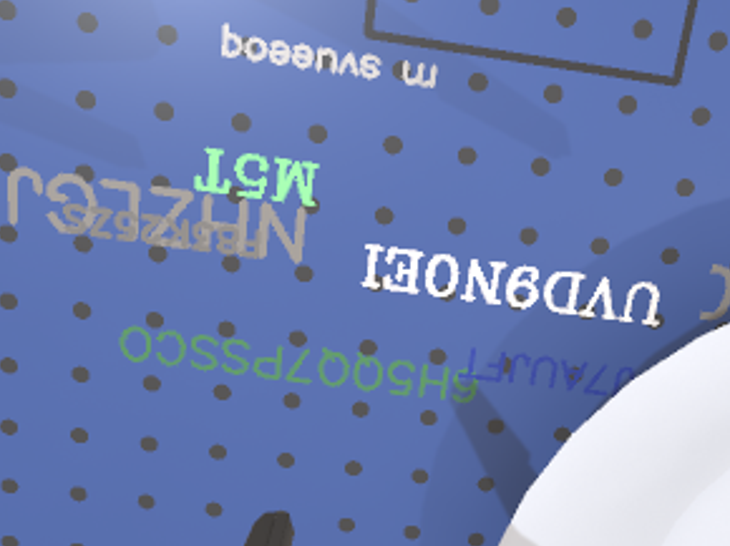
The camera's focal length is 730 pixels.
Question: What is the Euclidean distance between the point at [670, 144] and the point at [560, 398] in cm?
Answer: Approximately 6.6 cm

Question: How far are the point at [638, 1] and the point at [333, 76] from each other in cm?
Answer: Approximately 6.6 cm

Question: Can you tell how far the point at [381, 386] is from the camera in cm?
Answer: Approximately 18 cm

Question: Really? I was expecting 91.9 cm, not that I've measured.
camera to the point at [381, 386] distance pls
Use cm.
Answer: Approximately 18 cm

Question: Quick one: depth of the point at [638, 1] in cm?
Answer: Approximately 13.6 cm

